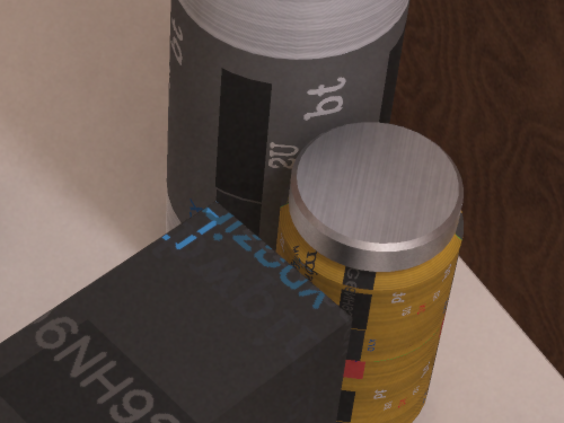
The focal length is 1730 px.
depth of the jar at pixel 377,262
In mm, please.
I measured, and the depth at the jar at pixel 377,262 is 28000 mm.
I think there's been a mix-up: it looks like 599 mm, not 28000 mm.
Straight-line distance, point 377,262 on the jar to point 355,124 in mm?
59 mm
